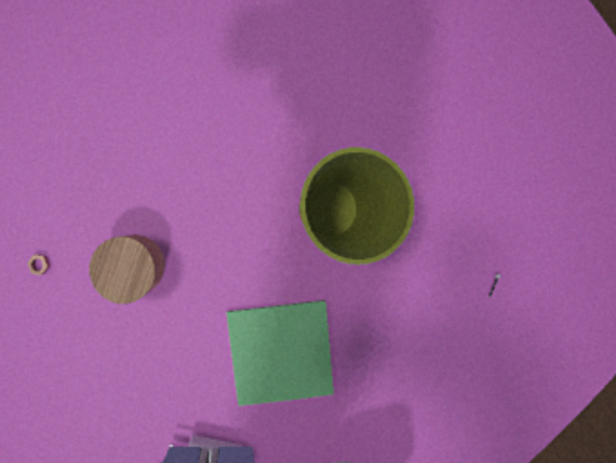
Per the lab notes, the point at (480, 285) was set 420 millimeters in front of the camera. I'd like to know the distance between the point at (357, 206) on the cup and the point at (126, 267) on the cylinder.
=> I get 177 millimeters.
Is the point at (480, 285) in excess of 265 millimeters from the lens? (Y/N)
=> Y
